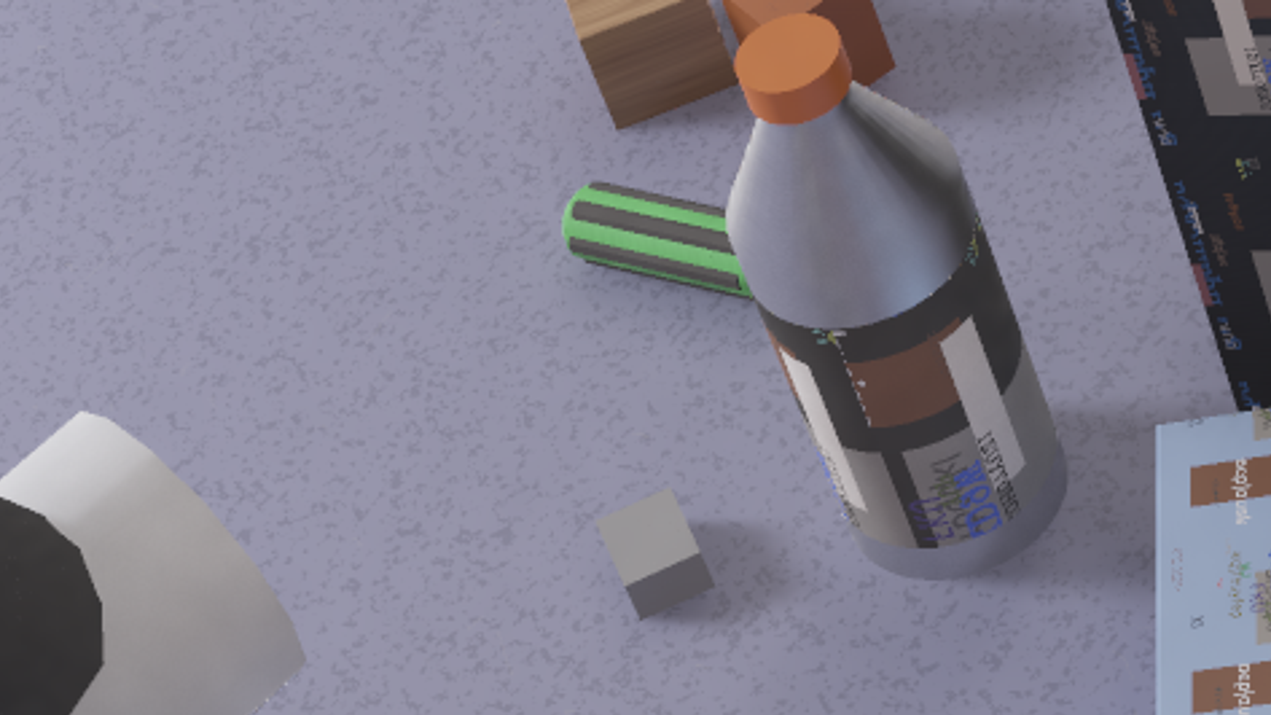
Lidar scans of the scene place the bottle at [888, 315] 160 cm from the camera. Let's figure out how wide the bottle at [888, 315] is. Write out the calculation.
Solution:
Distance from the camera = 160.0 cm, as given
Opposite edges: (771, 338), (991, 250)
Size in the image = √((991 − 771)² + (338 − 250)²) = 237 px
Focal length ≈ 5400 px
Actual size = distance from the camera × size in the image / focal length = 160.0 × 237 / 5400 = 7.0 cm
